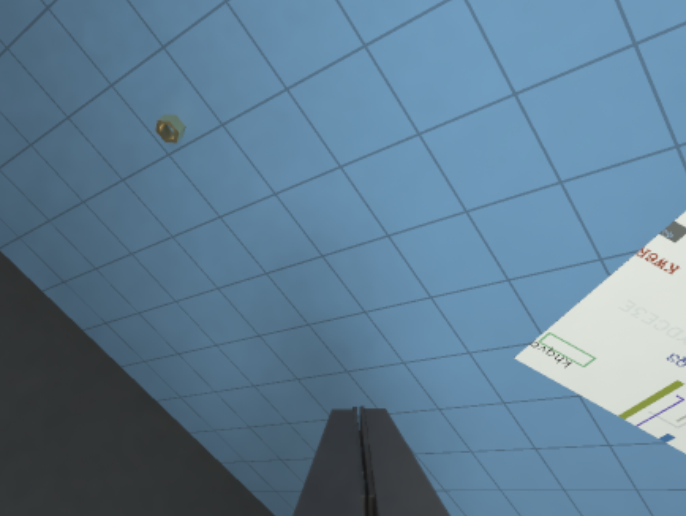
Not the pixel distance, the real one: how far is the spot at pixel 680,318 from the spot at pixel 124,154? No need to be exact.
approx. 30 cm
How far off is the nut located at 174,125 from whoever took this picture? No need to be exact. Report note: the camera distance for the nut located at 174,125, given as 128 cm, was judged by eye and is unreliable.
approx. 31 cm
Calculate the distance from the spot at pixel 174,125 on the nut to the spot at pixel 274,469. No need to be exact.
approx. 35 cm
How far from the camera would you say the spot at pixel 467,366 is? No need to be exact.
approx. 37 cm
